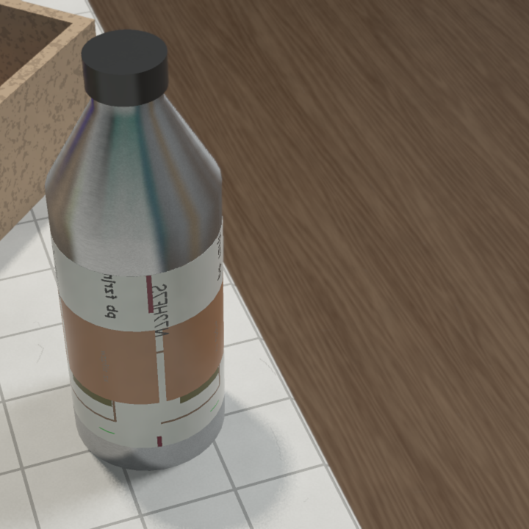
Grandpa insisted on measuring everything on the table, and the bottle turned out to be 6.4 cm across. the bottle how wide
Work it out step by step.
Actual size = 6.4 cm (from the question)
So the width is 6.4 cm.
